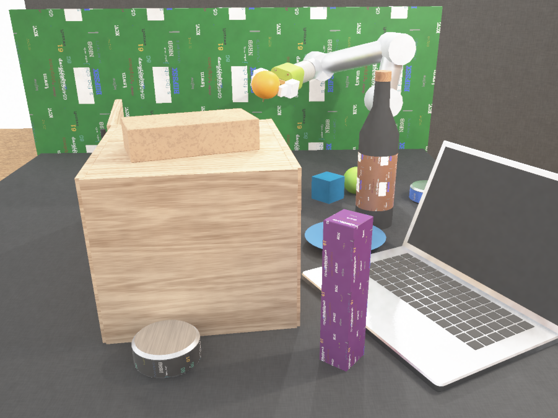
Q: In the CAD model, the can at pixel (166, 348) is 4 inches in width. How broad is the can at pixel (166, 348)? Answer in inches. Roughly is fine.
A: 4 inches
